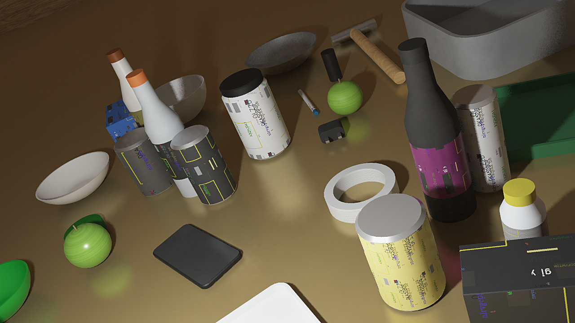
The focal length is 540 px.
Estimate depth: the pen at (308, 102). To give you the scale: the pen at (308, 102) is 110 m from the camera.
110 m can't be right. It looks like about 106.2 cm.
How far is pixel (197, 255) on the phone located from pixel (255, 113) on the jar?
Approximately 25.9 cm
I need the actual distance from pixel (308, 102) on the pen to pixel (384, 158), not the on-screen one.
Approximately 28 cm
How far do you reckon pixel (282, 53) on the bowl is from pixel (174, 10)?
Approximately 103.8 cm
